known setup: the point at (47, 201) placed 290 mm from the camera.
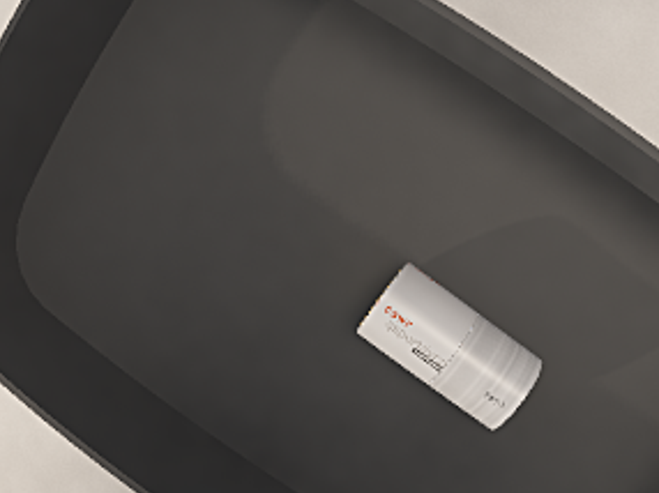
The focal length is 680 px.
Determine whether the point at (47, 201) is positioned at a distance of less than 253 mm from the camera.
no
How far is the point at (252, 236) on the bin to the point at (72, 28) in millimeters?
112
